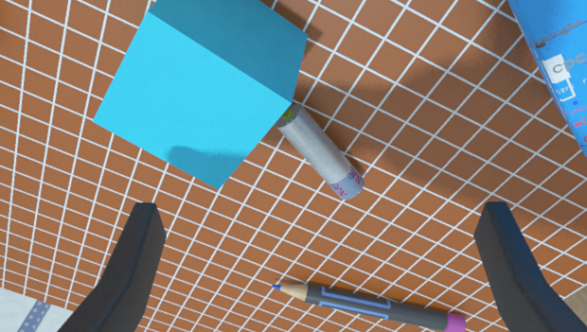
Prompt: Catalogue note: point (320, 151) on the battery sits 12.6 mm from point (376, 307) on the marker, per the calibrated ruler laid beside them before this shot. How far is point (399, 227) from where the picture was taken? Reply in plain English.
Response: Roughly 24.5 cm from the viewpoint.

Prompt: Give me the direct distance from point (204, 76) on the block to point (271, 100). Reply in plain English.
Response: Close to 2.2 cm.

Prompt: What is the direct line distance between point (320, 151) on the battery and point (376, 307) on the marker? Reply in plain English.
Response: About 12.6 cm, going by the photo. Is 12.6 mm a typo?

